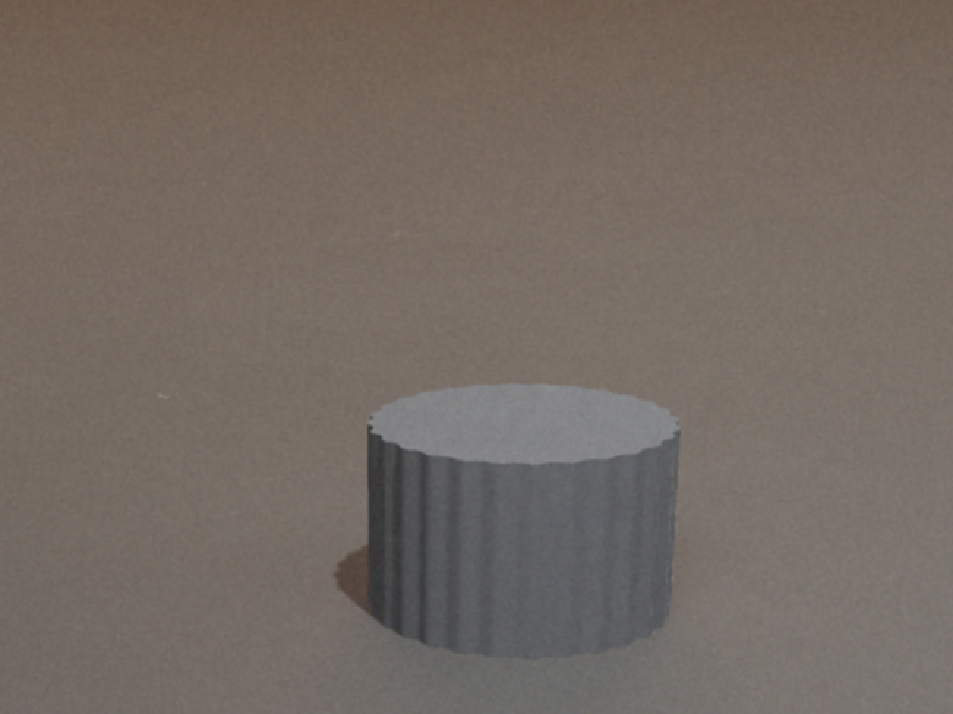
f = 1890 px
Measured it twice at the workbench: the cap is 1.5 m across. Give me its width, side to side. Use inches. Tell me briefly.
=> Roughly 1.5 inches. The 1.5 m figure must have the wrong number or unit.
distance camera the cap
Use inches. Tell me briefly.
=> The depth is 8.6 inches.
